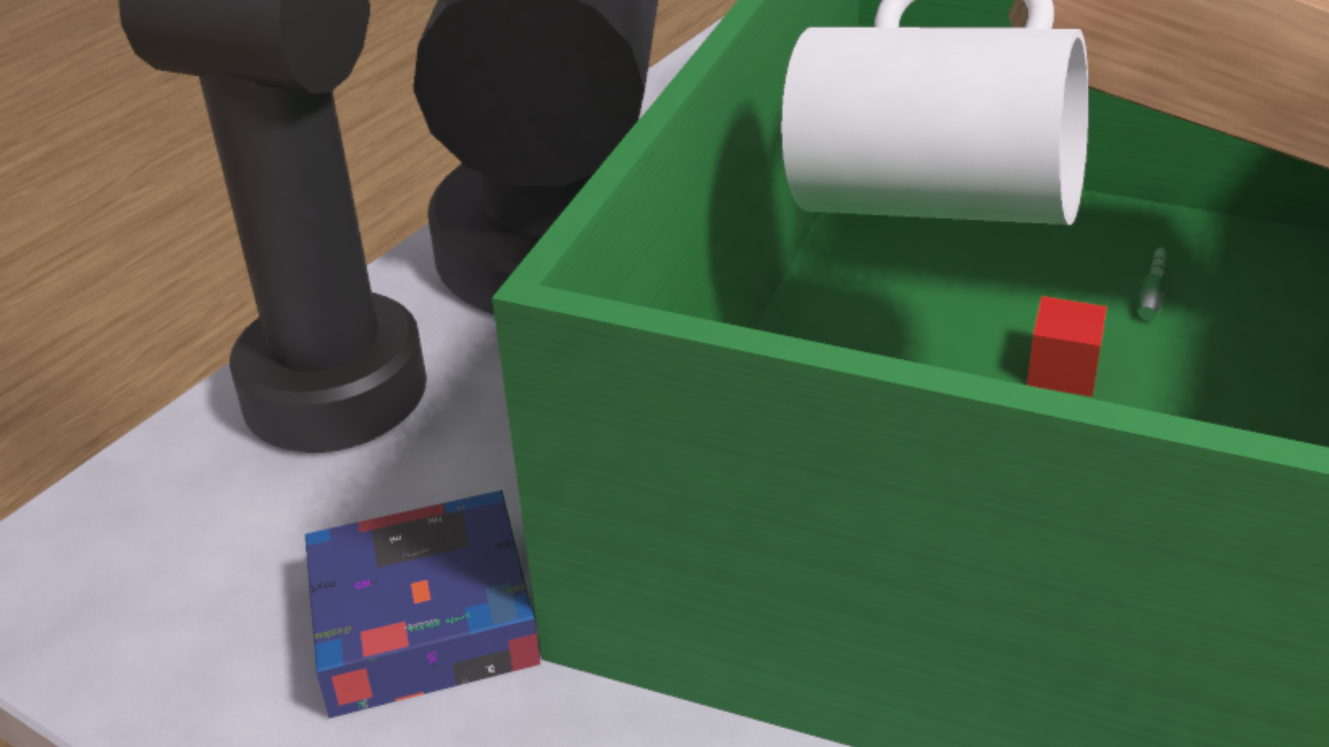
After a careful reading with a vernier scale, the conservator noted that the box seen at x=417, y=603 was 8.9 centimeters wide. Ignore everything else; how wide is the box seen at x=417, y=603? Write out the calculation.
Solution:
Physical size = 8.9 cm (given)
There's nothing to calculate: the width is 8.9 cm.
